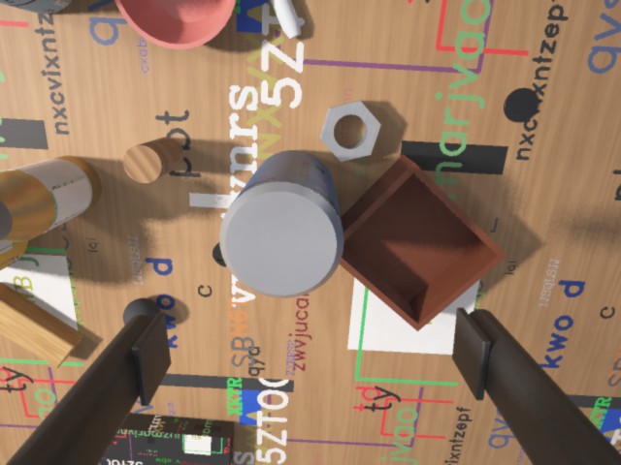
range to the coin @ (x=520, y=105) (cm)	29.9
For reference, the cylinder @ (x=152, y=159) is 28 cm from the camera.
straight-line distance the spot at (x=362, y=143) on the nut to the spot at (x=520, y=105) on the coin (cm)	12.7
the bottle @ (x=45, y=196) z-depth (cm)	27
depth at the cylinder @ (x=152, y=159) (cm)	28
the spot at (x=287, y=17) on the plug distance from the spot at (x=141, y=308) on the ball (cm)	26.2
